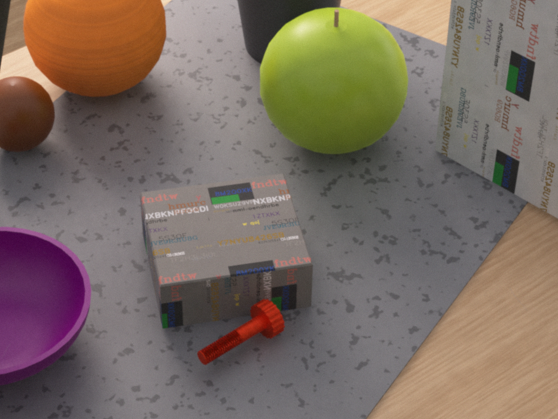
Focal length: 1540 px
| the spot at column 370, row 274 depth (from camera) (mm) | 816 |
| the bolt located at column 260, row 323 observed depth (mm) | 772 |
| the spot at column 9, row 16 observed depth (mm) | 2348 |
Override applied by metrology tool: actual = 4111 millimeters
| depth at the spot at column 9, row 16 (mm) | 4111 |
